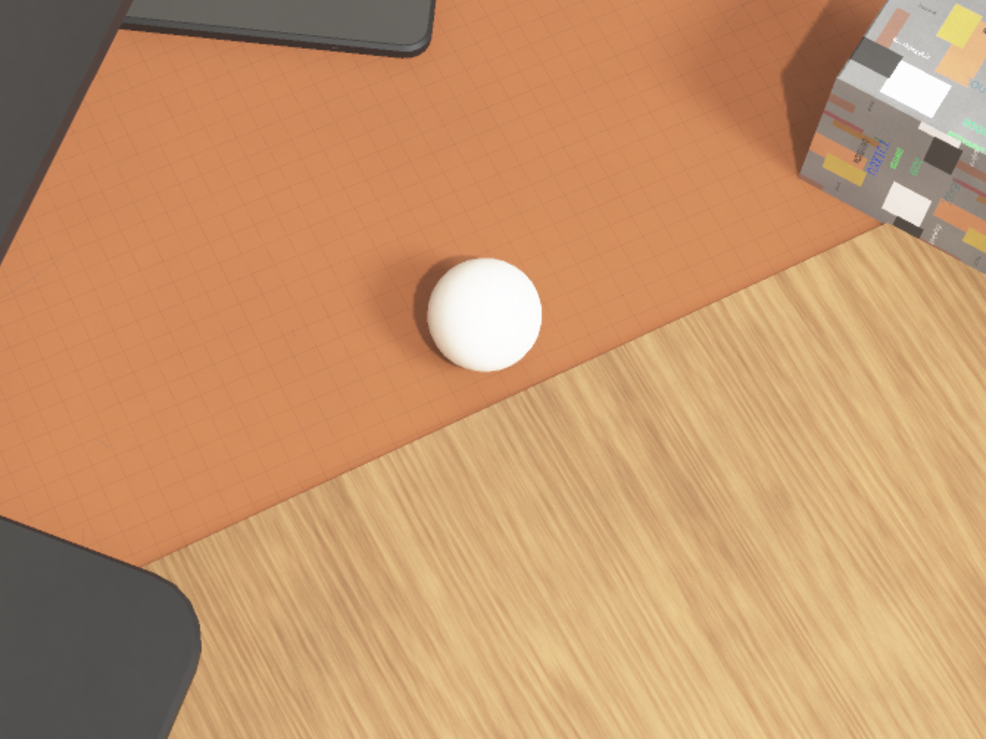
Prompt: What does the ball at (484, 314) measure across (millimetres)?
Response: roughly 39 millimeters

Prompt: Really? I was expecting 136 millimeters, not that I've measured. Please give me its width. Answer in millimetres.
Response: roughly 39 millimeters

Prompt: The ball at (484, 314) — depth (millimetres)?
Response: roughly 825 millimeters

